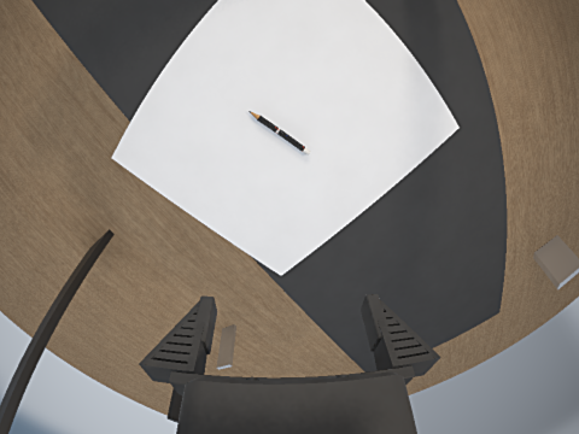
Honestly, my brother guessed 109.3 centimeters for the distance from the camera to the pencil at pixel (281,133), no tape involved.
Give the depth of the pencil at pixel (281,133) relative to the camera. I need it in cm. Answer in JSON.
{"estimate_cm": 38.4}
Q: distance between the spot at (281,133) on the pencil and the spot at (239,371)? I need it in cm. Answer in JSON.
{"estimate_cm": 274}
